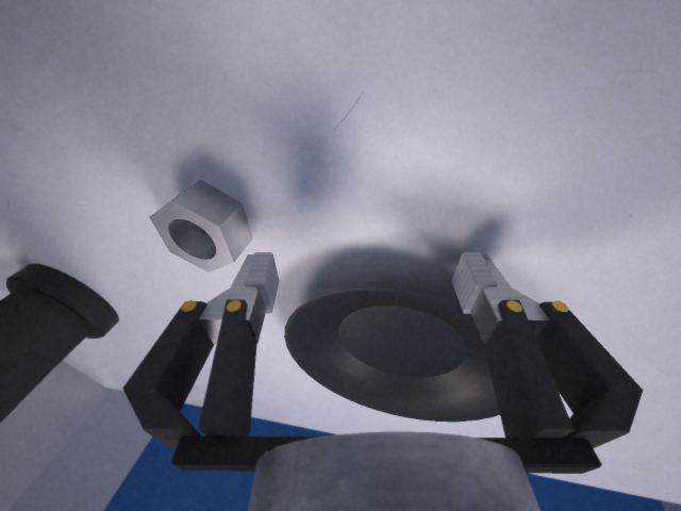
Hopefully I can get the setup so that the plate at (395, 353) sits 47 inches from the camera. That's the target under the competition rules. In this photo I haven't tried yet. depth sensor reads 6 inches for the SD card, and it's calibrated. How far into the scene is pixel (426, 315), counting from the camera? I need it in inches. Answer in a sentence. Pixel (426, 315) has a depth from the camera of 6 inches.
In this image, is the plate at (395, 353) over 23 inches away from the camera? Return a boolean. false
